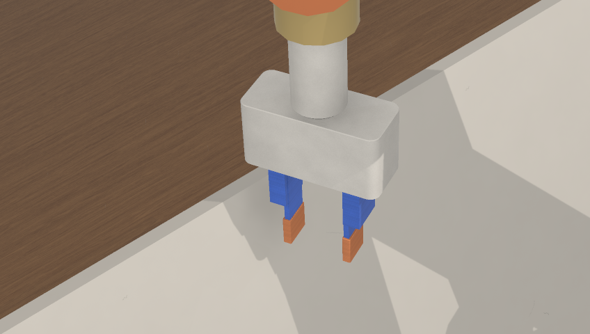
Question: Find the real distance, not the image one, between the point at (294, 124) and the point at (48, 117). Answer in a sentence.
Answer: They're about 103.6 inches apart.

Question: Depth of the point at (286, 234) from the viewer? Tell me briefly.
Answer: Close to 44.3 inches.

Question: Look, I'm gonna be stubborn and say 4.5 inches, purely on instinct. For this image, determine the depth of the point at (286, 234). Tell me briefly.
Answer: About 44.3 inches.

